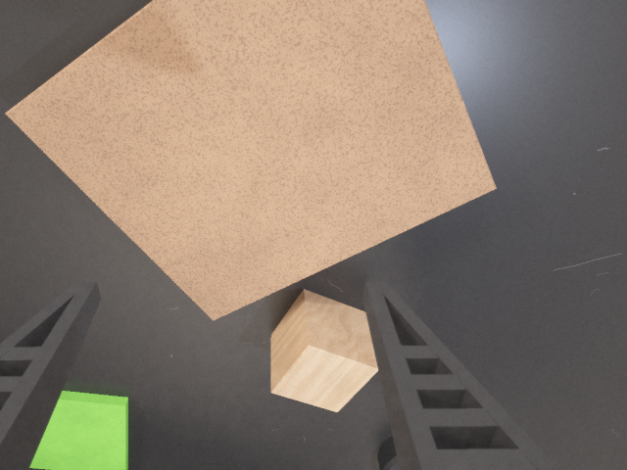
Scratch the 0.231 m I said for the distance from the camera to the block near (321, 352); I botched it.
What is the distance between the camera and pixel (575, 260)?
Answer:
around 0.282 m
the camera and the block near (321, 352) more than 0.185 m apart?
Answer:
yes
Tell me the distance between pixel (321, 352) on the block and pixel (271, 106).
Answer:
around 0.134 m
